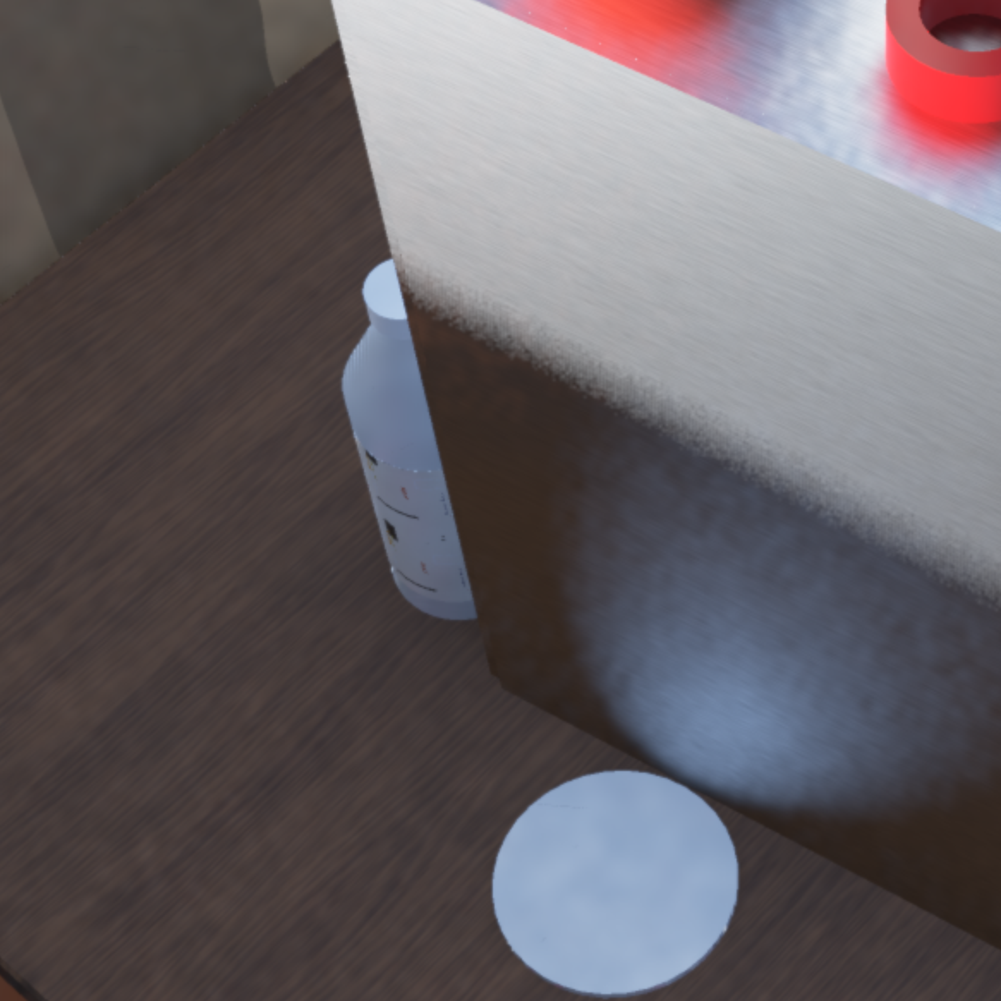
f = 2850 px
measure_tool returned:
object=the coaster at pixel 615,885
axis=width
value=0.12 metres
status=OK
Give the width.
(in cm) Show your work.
Actual span = 12.0 cm (as stated)
Answer: 12.0 cm
